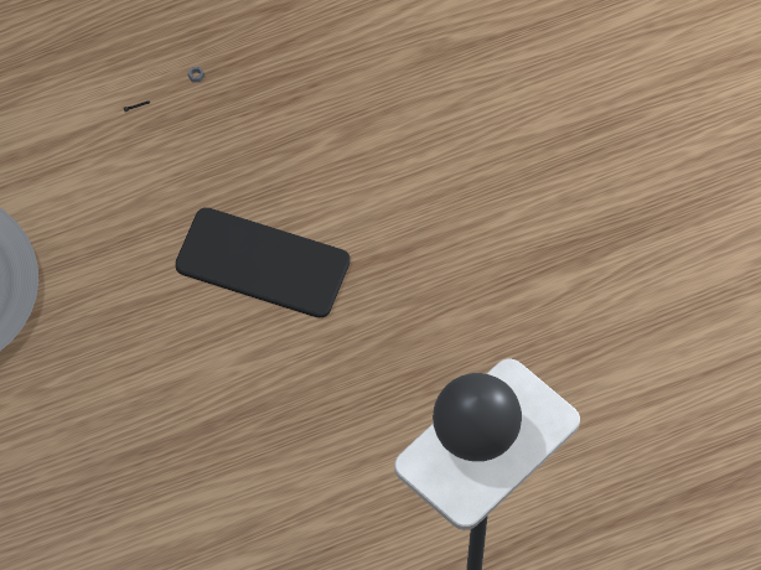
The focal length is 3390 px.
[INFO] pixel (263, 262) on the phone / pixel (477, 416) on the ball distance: 0.53 m
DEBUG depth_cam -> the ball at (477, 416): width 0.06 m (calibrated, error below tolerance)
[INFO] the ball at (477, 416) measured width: 0.06 m
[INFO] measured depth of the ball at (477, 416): 2.3 m
